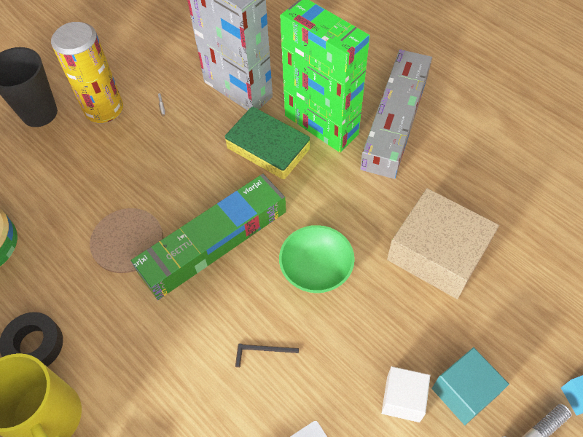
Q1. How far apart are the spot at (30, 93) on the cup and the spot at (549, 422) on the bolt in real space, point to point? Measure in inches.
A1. 27.4 inches

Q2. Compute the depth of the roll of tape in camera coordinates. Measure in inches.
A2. 26.9 inches

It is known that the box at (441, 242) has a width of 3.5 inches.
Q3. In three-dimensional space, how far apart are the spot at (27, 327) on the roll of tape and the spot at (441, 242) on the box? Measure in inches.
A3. 17.9 inches

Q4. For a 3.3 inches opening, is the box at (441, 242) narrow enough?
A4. no

